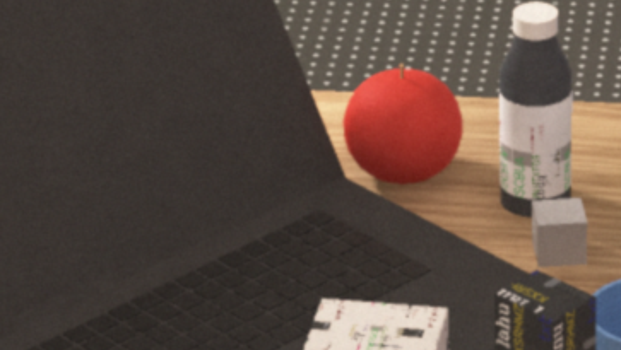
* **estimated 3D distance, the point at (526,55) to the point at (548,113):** 0.04m
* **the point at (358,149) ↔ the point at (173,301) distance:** 0.2m
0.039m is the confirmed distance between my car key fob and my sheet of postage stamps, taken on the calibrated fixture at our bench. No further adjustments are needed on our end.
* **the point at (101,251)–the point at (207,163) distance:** 0.11m
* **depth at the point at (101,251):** 2.41m
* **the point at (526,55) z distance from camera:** 2.44m
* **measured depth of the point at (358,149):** 2.51m
